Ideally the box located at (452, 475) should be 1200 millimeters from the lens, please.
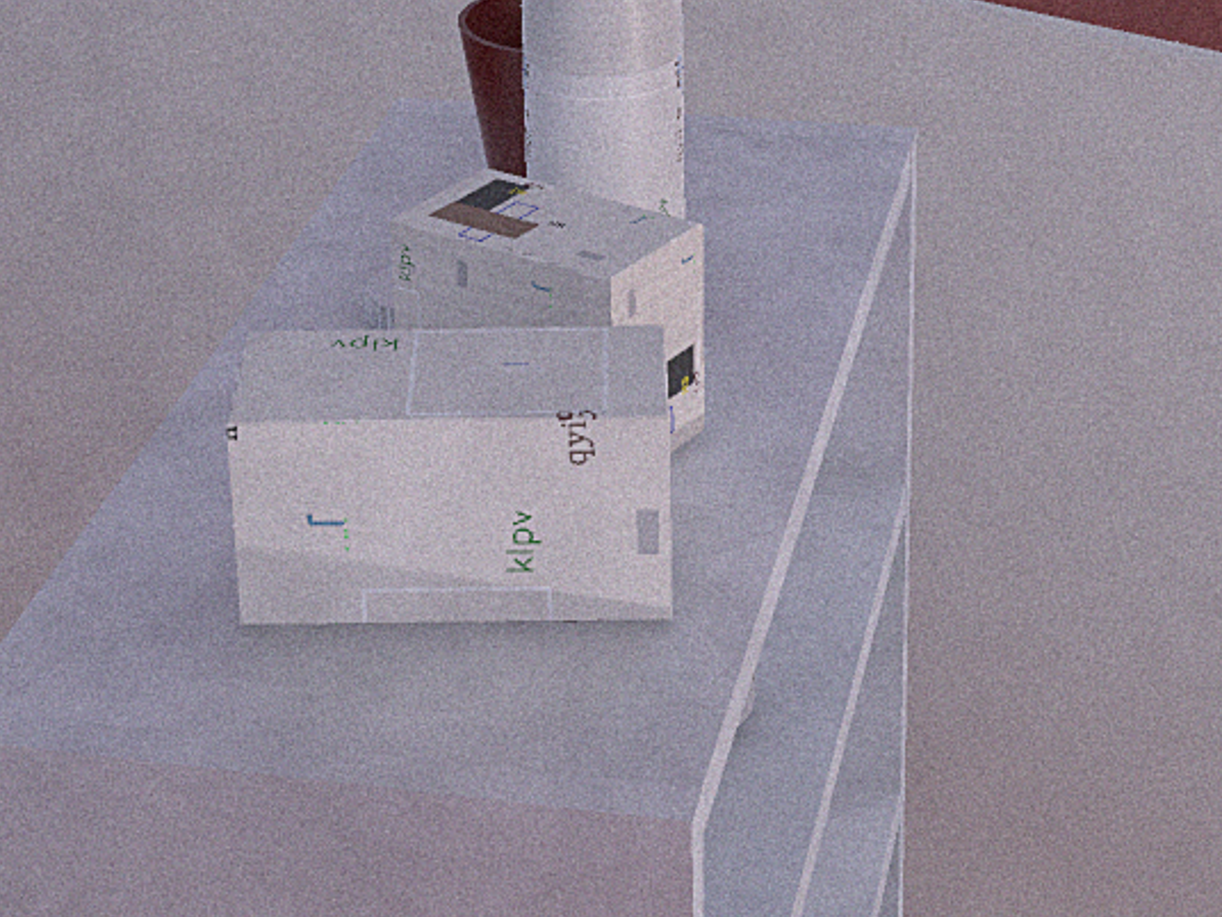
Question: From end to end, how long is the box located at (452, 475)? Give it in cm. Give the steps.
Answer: Depth: about 99.4 cm
Endpoints: (232, 479), (669, 472)
Size in the image = sqrt((669 - 232)^2 + (479 - 472)^2) = 437 px
Focal length: about 3210 px
True size = depth * size in the image / focal length = 99.4 * 437 / 3210 = 13.5 cm
